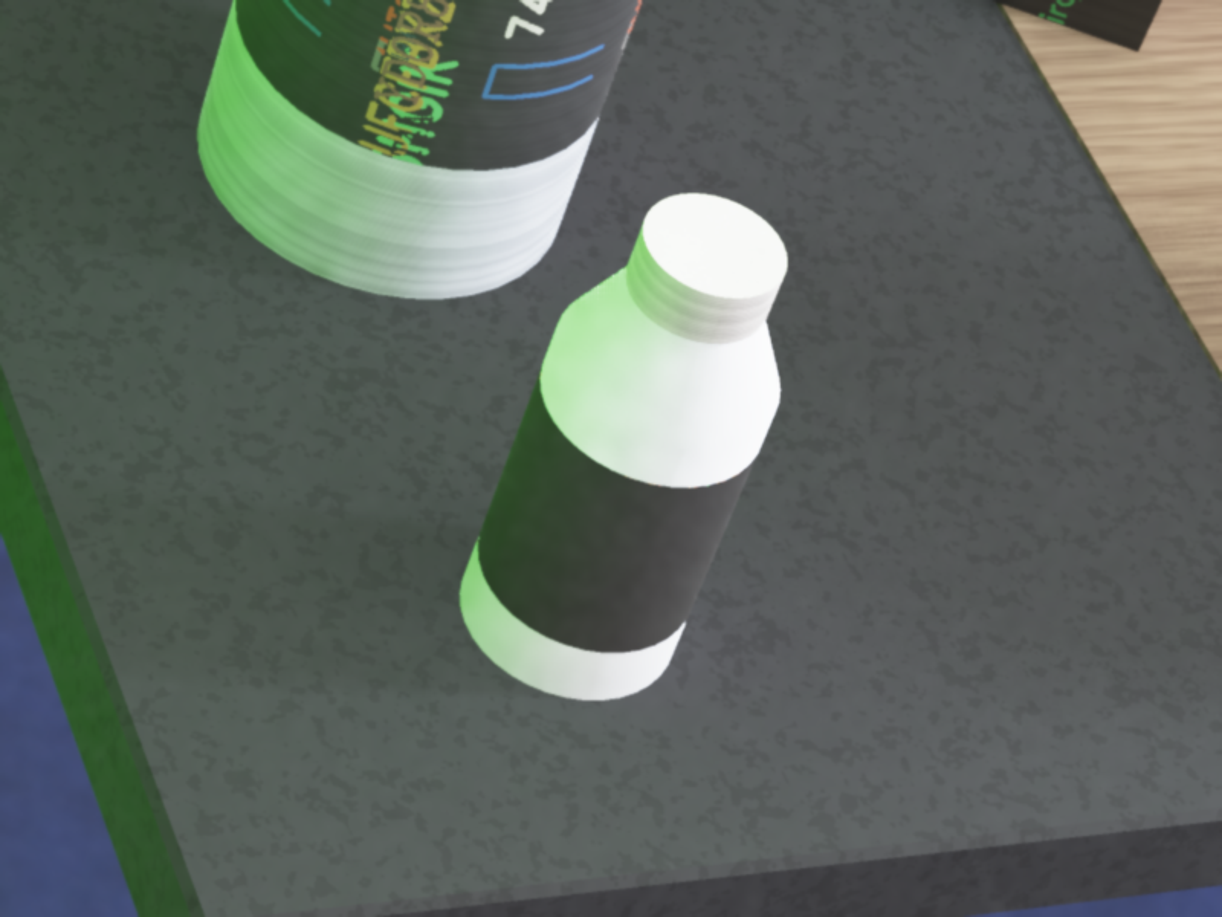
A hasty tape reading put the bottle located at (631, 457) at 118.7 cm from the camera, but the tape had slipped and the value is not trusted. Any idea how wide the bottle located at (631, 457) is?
4.7 cm

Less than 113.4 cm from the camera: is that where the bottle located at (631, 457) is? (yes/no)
yes

